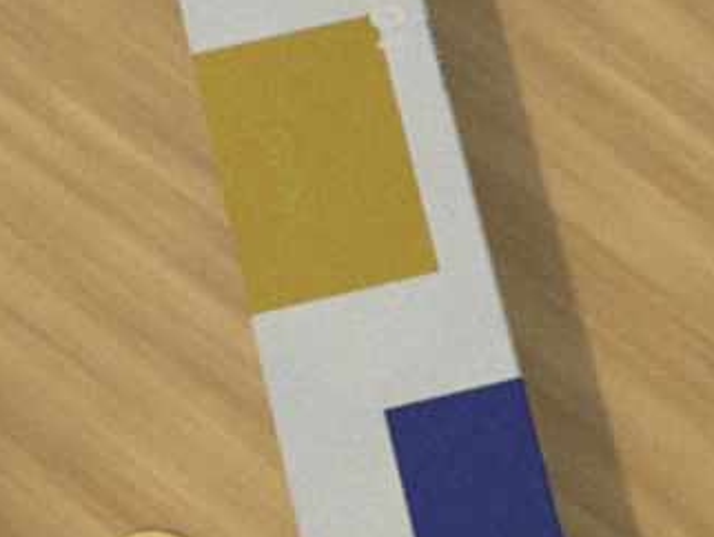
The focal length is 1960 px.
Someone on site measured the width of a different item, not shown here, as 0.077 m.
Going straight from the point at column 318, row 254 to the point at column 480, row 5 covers 0.078 m.
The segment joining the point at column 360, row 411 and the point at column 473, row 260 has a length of 0.033 m.
